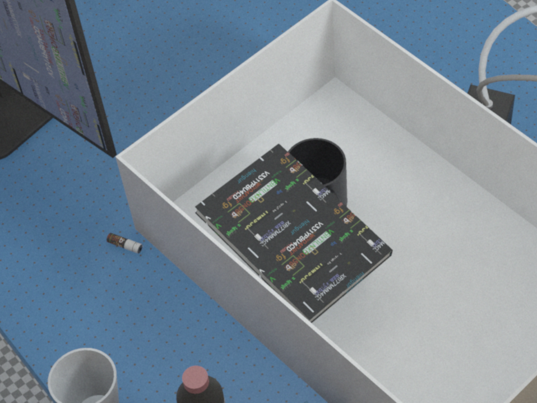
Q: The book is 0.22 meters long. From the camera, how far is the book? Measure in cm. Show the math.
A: Physical span = 22.0 cm (your figure)
Opposite edges: (236, 175), (352, 288)
Apparent span = sqrt((352 - 236)^2 + (288 - 175)^2) = 162 px
Focal length ≈ 1270 px
Distance from the camera = focal length * physical span / apparent span = 1270 * 22.0 / 162 = 172.5 cm
